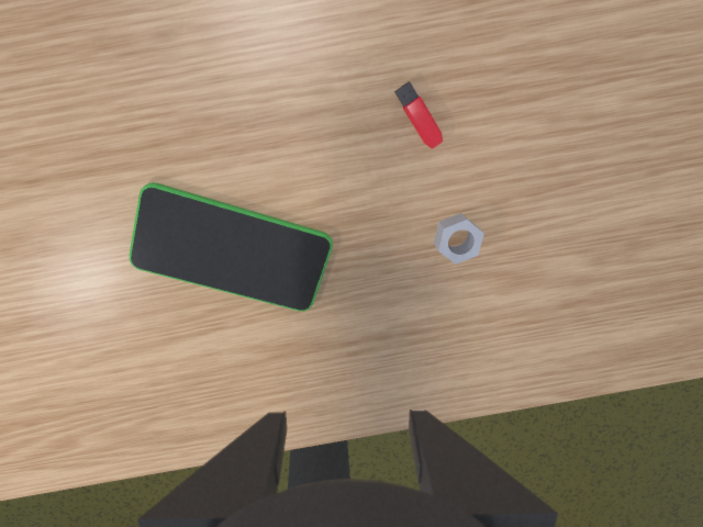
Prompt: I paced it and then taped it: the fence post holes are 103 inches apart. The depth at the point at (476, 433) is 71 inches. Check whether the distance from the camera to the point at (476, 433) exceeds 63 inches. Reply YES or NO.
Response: YES

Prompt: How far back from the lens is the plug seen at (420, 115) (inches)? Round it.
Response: 15

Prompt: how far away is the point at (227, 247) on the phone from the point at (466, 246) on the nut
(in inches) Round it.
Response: 9

